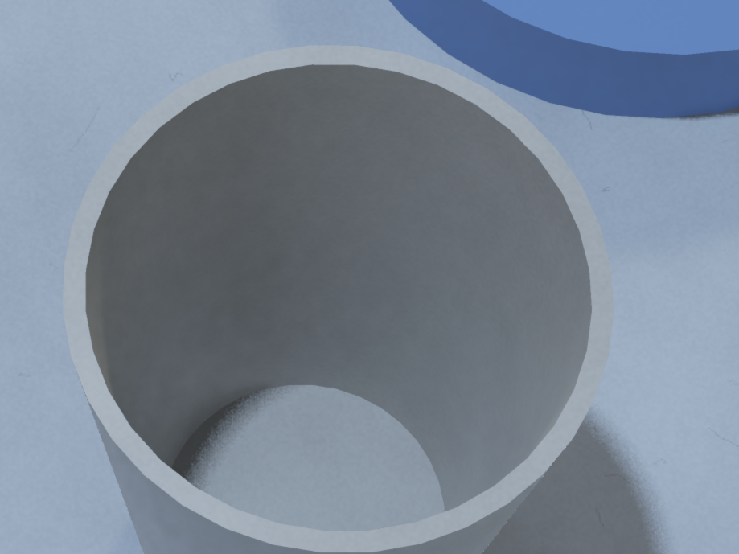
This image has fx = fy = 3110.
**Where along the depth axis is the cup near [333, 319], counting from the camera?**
~495 millimetres

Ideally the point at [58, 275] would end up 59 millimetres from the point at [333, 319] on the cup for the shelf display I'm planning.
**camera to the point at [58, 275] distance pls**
~524 millimetres

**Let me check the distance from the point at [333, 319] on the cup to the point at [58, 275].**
~55 millimetres

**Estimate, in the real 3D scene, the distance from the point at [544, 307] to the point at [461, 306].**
~30 millimetres

